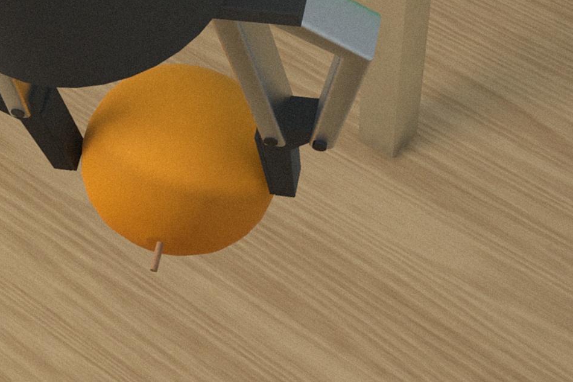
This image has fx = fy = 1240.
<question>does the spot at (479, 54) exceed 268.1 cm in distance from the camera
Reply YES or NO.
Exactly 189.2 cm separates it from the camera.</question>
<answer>NO.</answer>
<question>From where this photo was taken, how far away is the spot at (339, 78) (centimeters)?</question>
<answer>33.8 cm.</answer>
